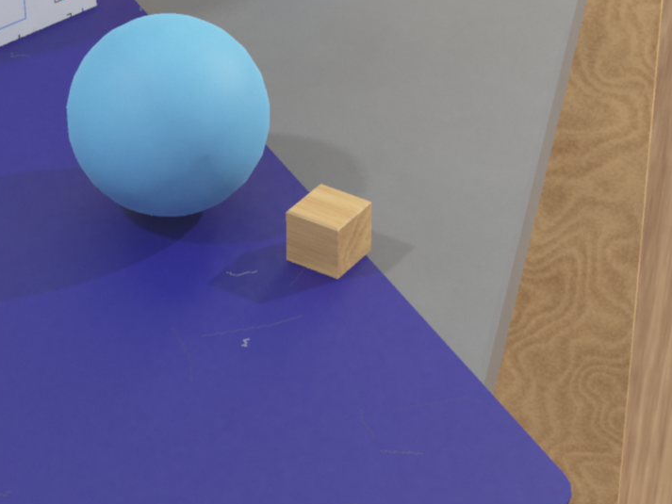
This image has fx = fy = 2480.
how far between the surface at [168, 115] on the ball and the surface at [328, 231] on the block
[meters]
Approx. 0.063 m
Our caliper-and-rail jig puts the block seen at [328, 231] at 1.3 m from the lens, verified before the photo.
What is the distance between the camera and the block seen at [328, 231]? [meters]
1.3 m
